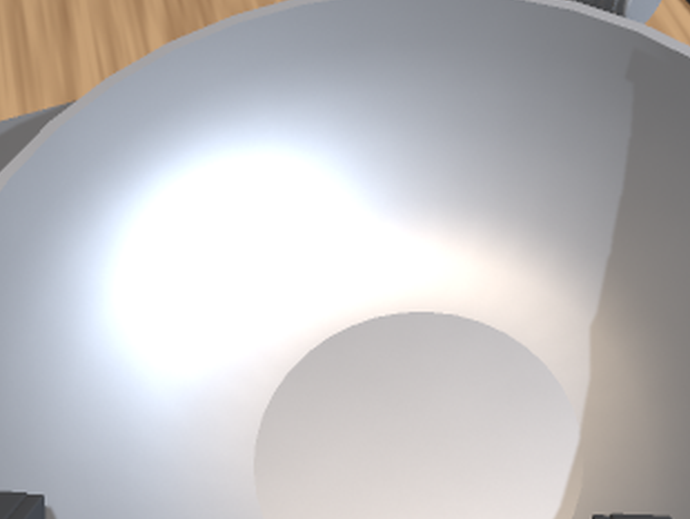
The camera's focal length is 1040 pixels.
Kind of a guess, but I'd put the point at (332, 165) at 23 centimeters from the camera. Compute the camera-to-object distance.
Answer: The distance from the camera to the point at (332, 165) is 26.9 centimeters.
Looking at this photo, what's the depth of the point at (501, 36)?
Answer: The point at (501, 36) sits 25.2 centimeters from the camera.
